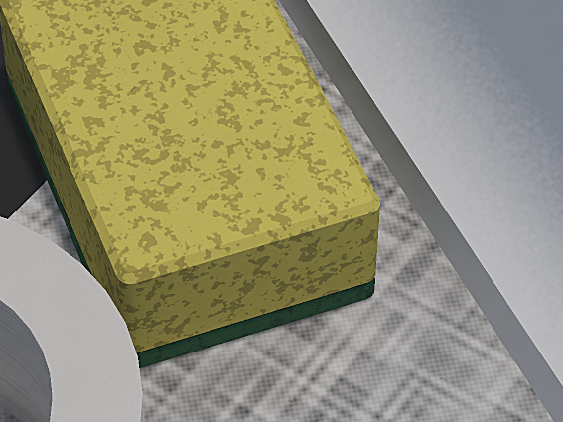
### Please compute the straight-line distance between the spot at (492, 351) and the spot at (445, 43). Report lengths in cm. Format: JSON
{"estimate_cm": 9.1}

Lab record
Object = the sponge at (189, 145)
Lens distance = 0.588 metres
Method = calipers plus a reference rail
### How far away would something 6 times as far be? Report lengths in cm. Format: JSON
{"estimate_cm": 352.8}

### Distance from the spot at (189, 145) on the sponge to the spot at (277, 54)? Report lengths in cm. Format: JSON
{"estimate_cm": 3.7}

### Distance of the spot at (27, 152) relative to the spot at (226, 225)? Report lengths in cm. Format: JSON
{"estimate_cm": 8.5}

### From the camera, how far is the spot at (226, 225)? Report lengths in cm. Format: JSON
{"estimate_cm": 57.2}

